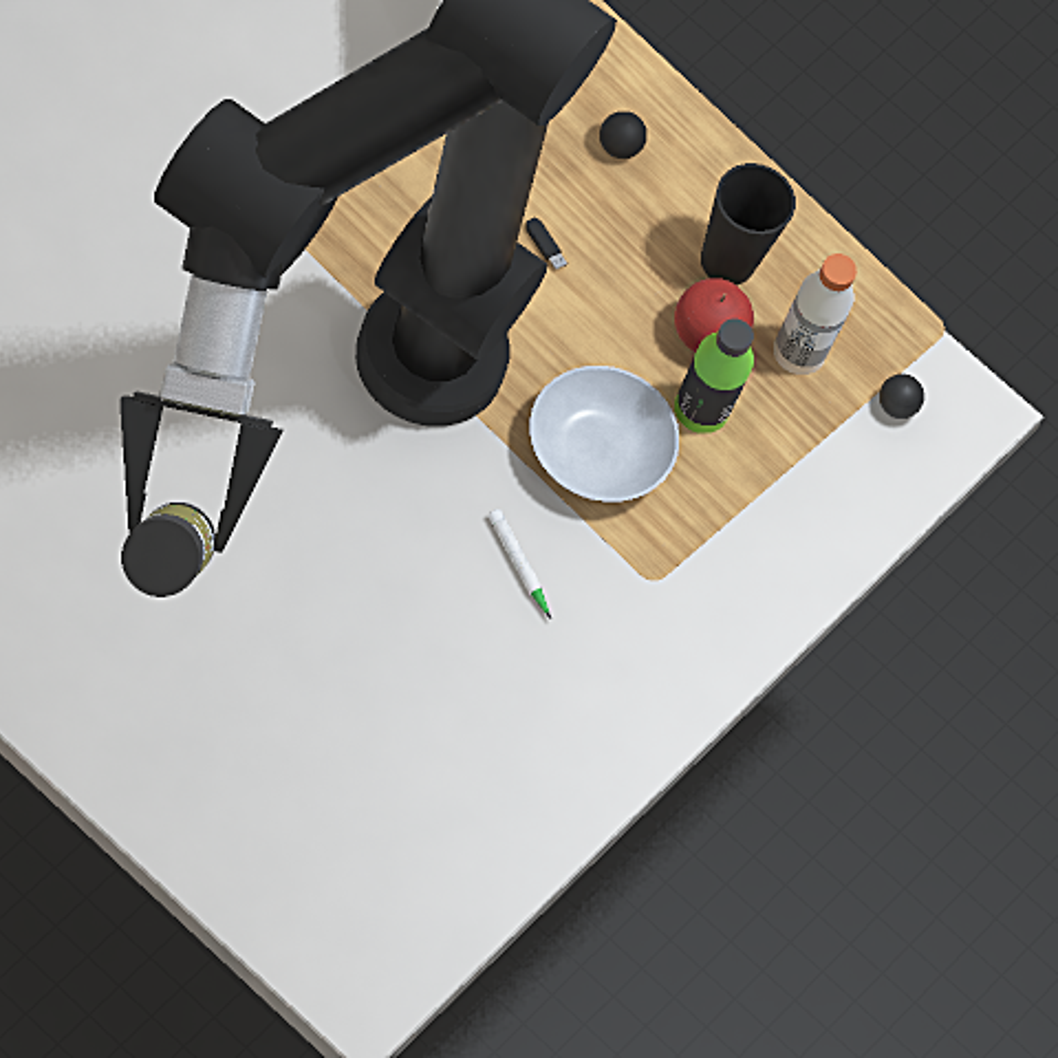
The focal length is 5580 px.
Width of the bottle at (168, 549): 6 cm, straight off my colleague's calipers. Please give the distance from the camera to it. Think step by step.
Actual size ≈ 6.0 cm (as stated)
Edge pixels: (141, 521), (196, 576)
Size in the image = sqrt((196 - 141)^2 + (576 - 521)^2) = 78 px
Distance from the camera = focal length * actual size / size in the image = 5580 * 6.0 / 78 = 429.2 cm
